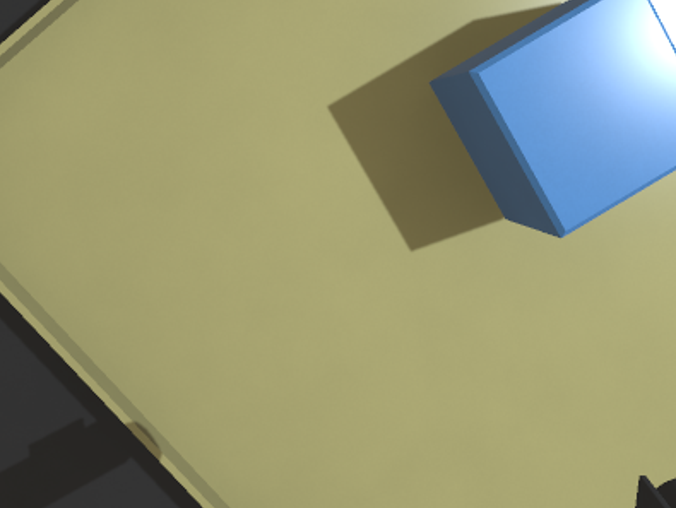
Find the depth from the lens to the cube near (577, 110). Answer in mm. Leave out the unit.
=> 189
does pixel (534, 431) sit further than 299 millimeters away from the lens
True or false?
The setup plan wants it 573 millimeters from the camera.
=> False
